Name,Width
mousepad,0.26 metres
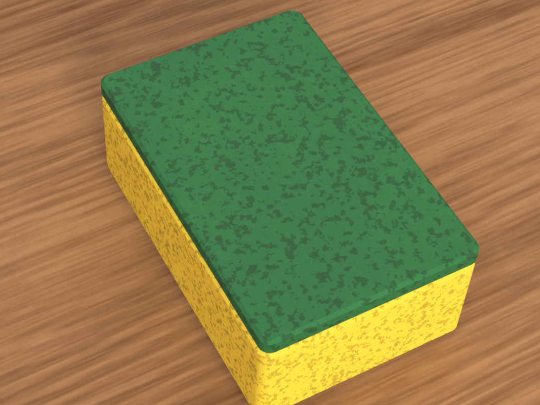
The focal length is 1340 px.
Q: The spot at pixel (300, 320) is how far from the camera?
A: 0.34 metres.
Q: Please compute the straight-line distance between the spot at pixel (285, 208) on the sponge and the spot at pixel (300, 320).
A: approx 0.04 metres
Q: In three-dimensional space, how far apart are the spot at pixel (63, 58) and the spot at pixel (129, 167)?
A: I'd say 0.07 metres.
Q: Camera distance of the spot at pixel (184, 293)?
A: Maybe 0.39 metres.
